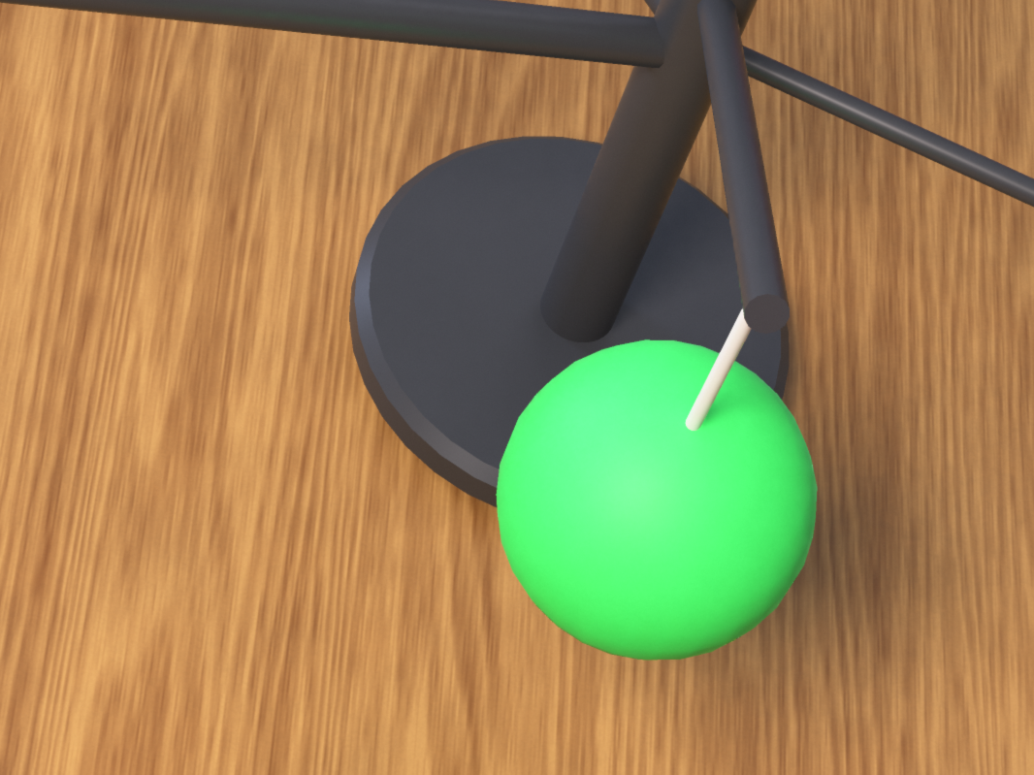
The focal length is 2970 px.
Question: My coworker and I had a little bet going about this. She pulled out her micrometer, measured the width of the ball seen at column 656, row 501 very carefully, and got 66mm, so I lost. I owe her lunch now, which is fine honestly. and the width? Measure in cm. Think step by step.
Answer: Real size ≈ 6.6 cm, as given
There's nothing to calculate: the width is 6.6 cm.
